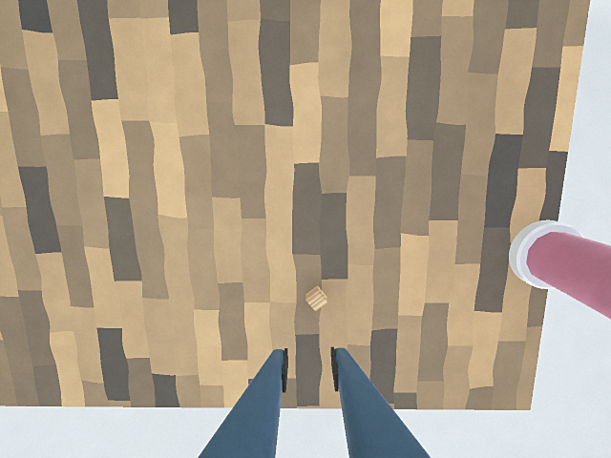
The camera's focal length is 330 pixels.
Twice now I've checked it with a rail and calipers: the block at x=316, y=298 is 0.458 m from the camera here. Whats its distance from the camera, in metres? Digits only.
0.458

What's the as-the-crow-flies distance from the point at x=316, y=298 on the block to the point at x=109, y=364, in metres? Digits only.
0.345

